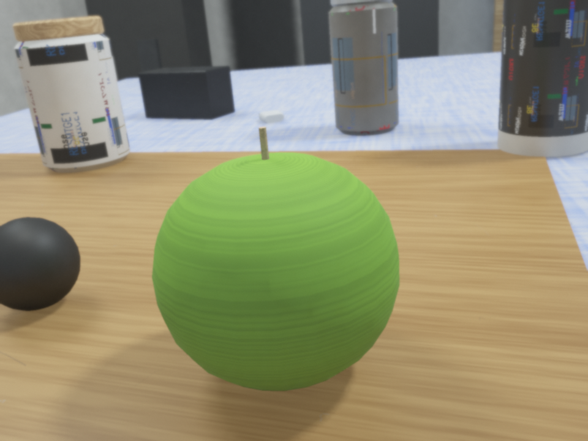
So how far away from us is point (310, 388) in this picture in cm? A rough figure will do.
19 centimetres, roughly.
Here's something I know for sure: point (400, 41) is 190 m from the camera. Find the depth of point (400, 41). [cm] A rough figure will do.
Roughly 187 centimetres. The 190 m figure must have the wrong number or unit.
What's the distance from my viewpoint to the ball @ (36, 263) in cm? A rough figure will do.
Looks like 24 centimetres.
